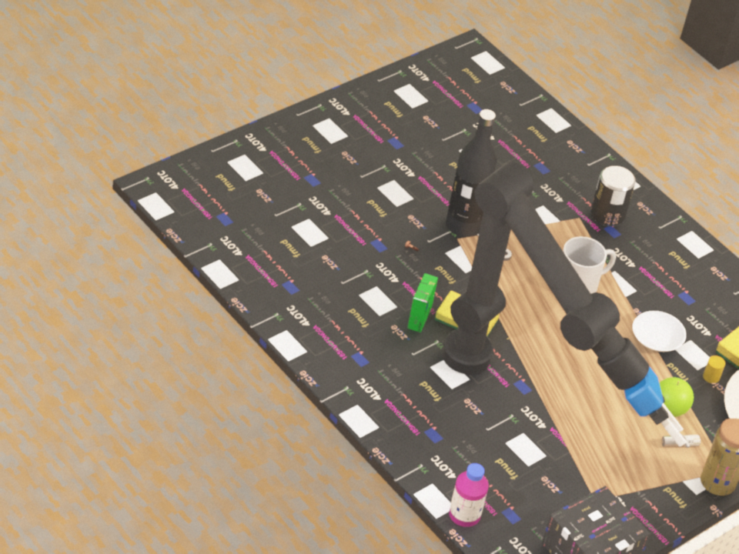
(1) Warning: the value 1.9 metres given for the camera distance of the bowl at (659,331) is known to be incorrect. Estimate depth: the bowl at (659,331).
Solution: 4.2 metres.
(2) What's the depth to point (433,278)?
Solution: 4.1 metres.
